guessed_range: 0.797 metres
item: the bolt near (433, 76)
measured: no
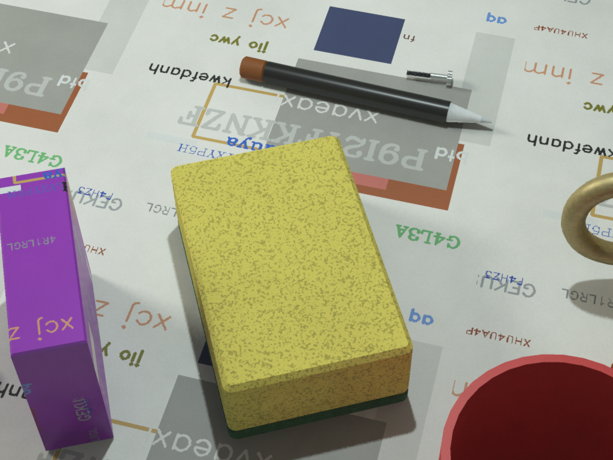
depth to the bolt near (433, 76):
0.61 metres.
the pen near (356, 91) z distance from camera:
0.598 metres.
